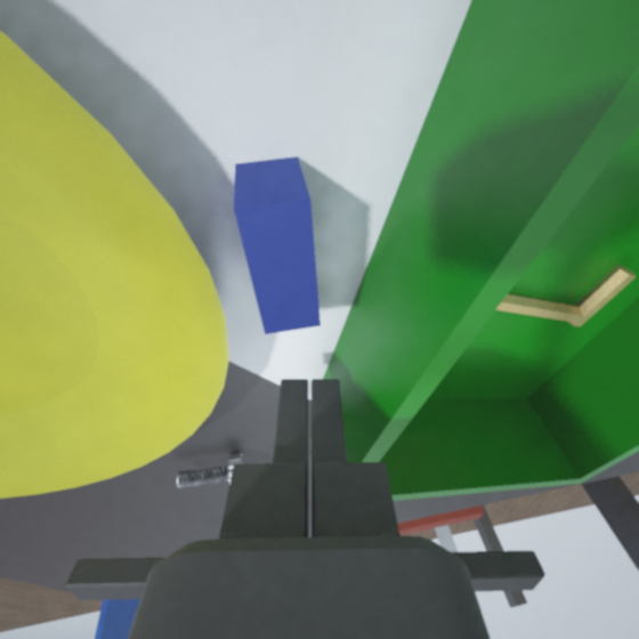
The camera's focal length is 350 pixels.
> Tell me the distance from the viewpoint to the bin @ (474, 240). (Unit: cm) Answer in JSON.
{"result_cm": 8.1}
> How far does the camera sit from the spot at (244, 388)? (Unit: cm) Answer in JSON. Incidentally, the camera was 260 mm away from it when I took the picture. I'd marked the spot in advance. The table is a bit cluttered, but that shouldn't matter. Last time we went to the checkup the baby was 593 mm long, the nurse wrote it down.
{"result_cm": 26}
